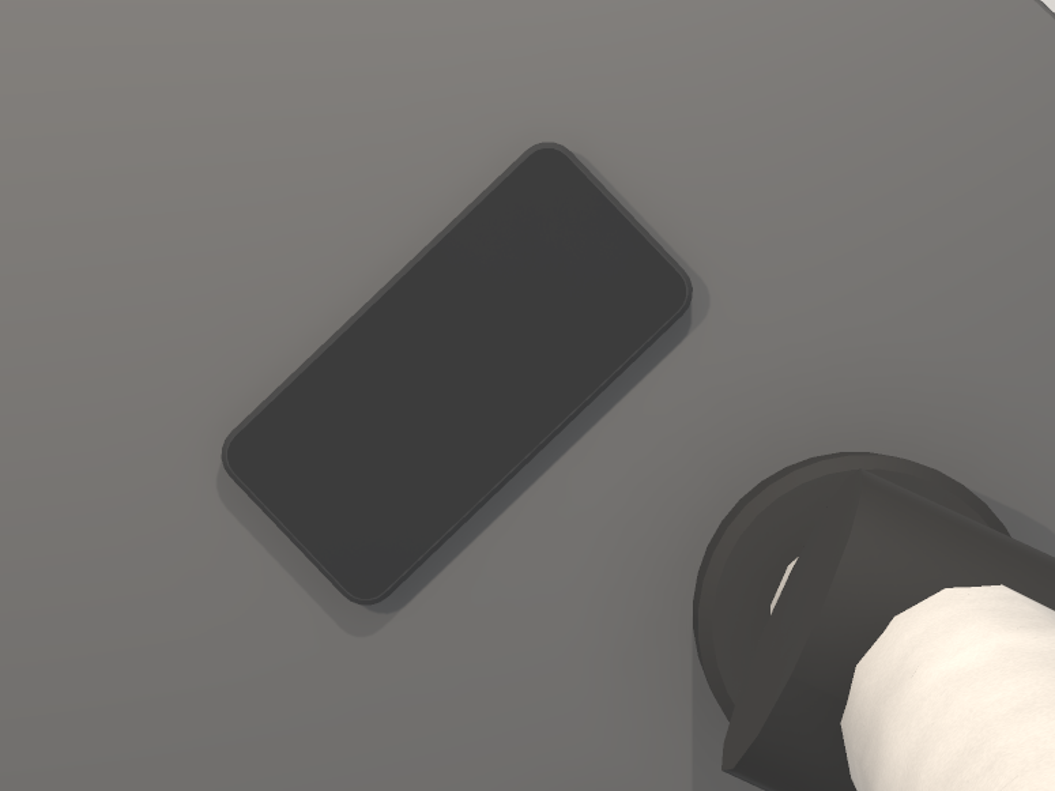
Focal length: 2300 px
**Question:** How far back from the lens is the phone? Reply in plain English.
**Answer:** The camera is 696 mm from the phone.

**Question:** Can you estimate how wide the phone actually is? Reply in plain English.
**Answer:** It's about 69 mm across.

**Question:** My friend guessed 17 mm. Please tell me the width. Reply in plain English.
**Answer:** The phone: about 69 mm.

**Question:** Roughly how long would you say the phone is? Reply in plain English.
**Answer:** 142 mm or so.

